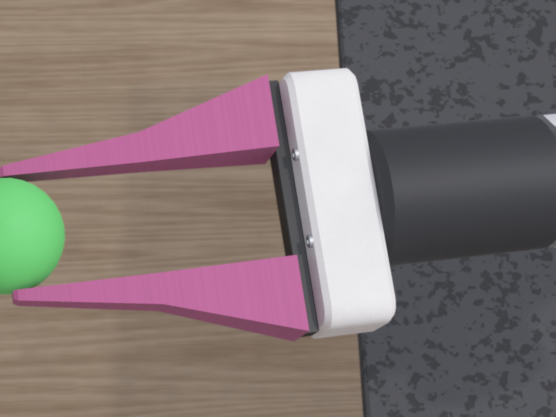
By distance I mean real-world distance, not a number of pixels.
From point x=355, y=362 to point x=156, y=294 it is 101 centimetres.
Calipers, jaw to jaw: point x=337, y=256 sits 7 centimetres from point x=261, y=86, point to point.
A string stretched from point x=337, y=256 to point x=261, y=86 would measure 7 centimetres.
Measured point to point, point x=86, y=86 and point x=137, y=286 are 121 centimetres apart.
